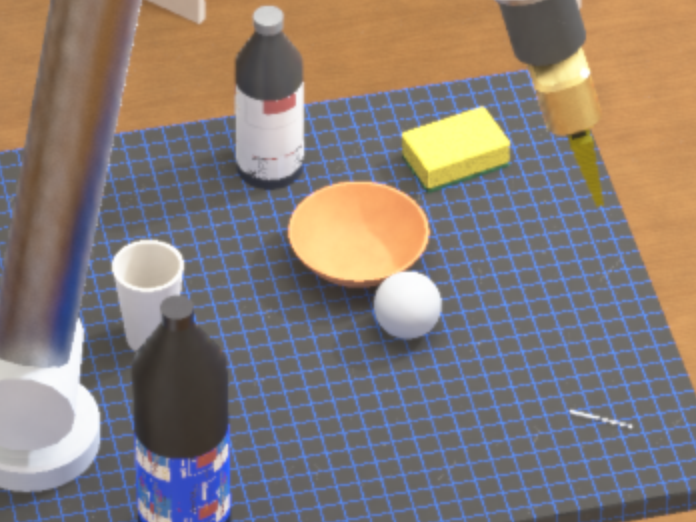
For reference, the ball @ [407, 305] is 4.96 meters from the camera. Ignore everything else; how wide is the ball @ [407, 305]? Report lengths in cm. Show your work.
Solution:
Distance from the camera ≈ 496.0 cm (given)
Endpoints: (375, 305), (441, 305)
Apparent span = 441 - 375 = 66 px
Focal length ≈ 4060 px
Physical span = distance from the camera · apparent span / focal length = 496.0 · 66 / 4060 = 8.1 cm
